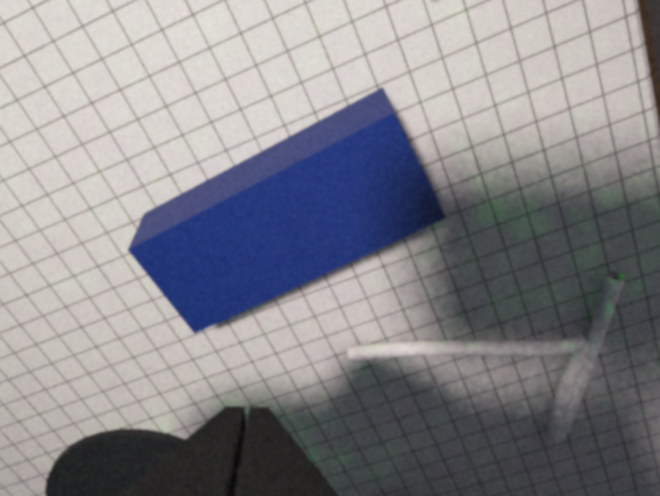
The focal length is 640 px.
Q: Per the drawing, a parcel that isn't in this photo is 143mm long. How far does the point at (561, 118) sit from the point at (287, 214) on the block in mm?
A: 95mm.
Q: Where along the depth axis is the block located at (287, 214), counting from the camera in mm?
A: 196mm.
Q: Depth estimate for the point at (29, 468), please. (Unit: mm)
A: 285mm.
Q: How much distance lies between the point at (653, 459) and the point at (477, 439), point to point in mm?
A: 82mm.
